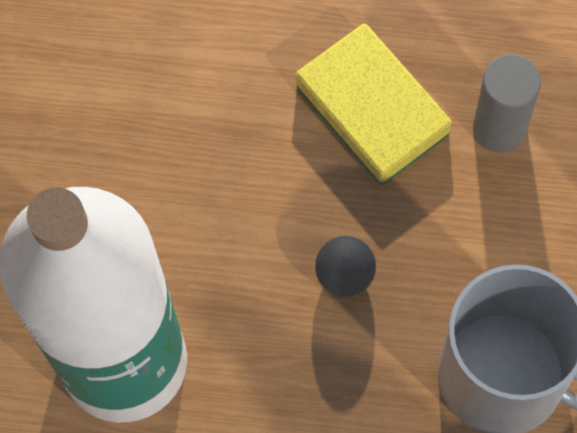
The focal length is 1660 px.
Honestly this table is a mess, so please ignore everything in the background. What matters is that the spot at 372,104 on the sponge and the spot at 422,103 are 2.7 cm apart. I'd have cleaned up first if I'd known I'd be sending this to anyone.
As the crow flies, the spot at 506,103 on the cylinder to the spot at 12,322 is 28.6 cm.
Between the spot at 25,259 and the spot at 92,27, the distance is 28.8 cm.
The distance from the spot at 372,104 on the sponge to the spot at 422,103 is 2.7 cm.
